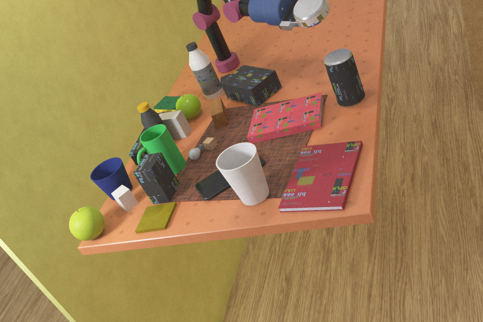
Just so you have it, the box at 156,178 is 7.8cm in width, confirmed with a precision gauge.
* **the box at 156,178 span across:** 7.8cm
